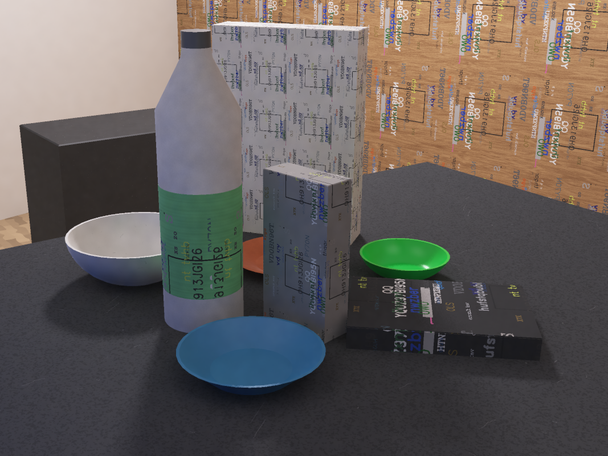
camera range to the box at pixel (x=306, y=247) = 82.2 cm.
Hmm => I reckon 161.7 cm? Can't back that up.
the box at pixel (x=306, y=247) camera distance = 82.2 cm.
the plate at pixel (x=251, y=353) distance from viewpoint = 80.9 cm.
